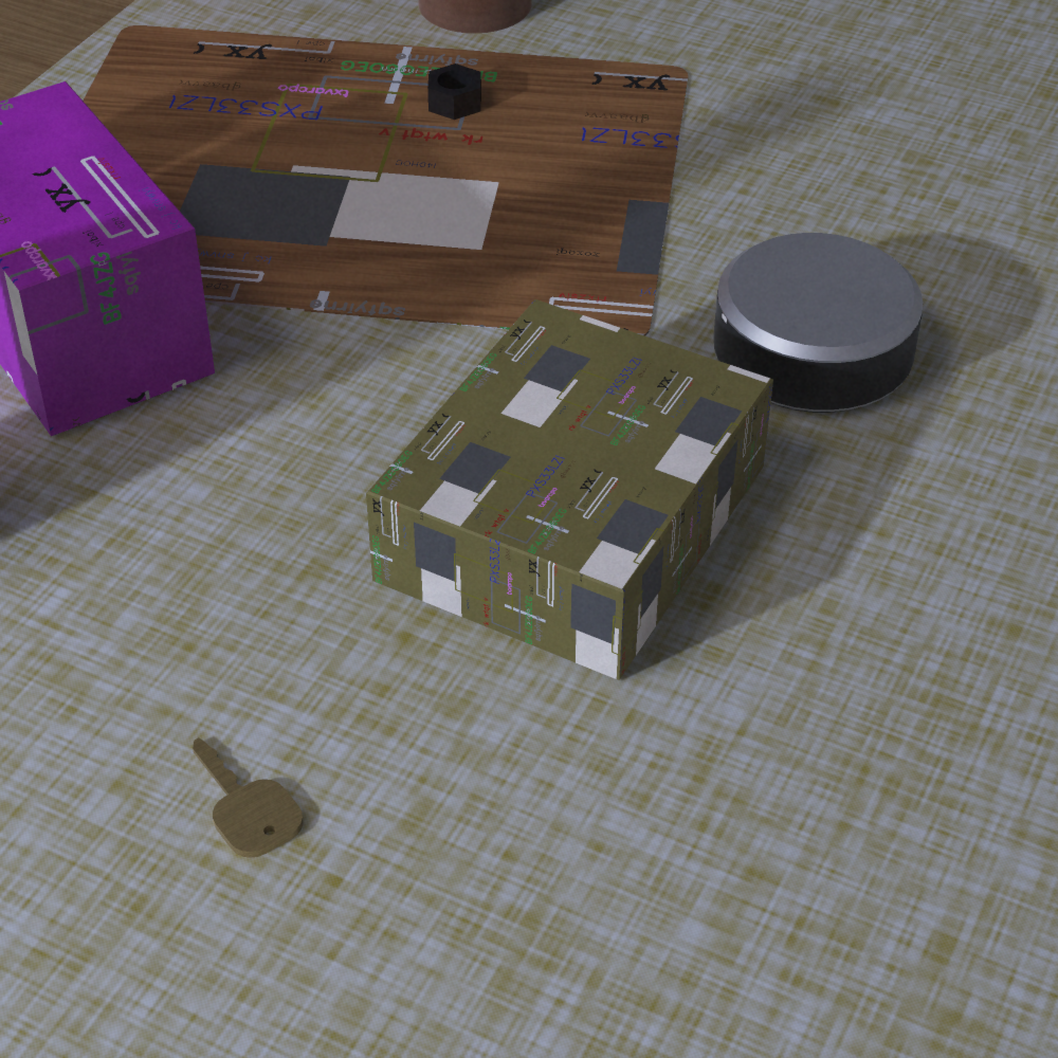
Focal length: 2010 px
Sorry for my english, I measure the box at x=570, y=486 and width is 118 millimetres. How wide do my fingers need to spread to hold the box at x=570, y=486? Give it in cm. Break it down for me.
Actual size = 11.8 cm (your figure)
No estimate is needed, so the answer is 11.8 cm.
